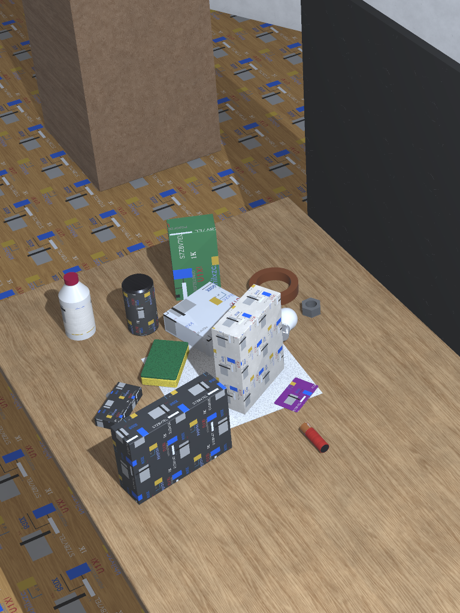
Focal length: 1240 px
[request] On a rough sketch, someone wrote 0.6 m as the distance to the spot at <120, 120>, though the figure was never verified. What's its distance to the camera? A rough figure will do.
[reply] The spot at <120, 120> sits 4.2 m from the camera.
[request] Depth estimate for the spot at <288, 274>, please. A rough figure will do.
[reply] The depth of the spot at <288, 274> is 2.7 m.
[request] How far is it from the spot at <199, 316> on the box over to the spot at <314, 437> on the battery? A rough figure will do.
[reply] A string stretched from the spot at <199, 316> on the box to the spot at <314, 437> on the battery would measure 0.4 m.
